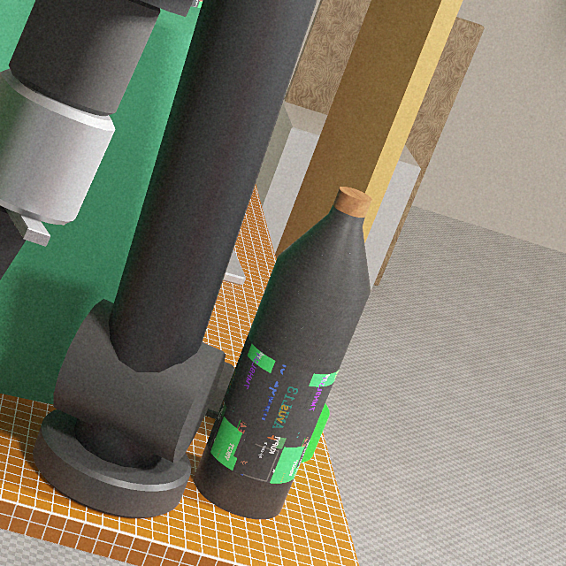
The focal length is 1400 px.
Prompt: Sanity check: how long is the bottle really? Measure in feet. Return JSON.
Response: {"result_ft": 1}

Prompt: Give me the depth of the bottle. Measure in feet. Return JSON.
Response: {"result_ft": 4}

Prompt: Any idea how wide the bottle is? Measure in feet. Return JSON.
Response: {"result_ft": 0.3}

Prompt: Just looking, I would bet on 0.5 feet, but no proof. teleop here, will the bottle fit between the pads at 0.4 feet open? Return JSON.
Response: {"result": true}

